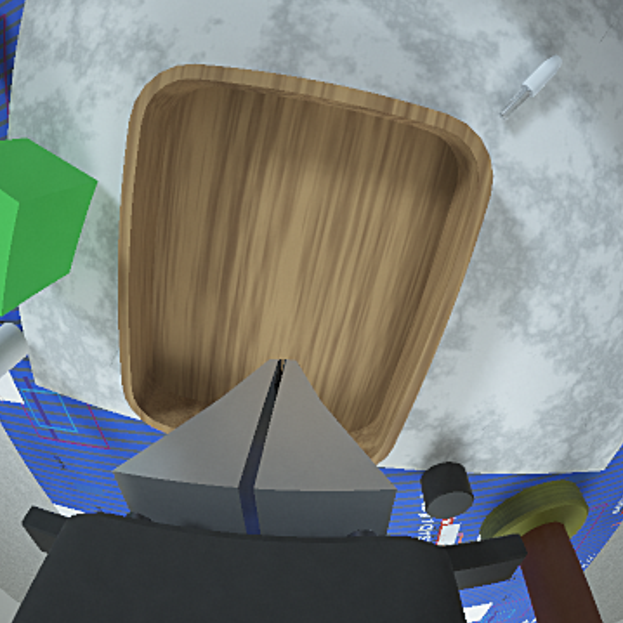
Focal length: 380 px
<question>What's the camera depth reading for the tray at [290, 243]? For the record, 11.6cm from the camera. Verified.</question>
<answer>11.6cm</answer>
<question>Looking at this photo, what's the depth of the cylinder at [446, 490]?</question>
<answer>14.1cm</answer>
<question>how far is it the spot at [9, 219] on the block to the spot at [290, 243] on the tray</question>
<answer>8.4cm</answer>
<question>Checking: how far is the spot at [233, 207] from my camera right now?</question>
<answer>11.2cm</answer>
